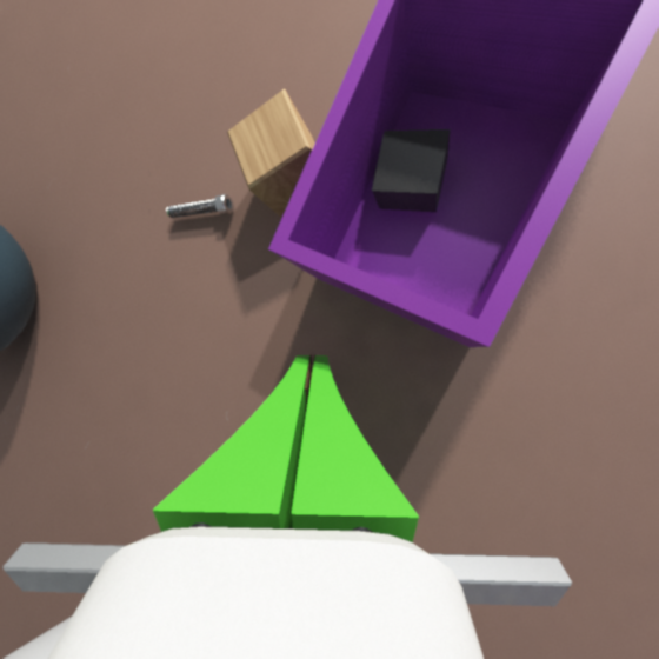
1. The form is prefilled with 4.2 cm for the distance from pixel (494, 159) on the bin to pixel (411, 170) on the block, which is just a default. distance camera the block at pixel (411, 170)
14.2 cm.
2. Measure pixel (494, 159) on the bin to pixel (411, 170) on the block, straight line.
Roughly 4.5 cm in a straight line.
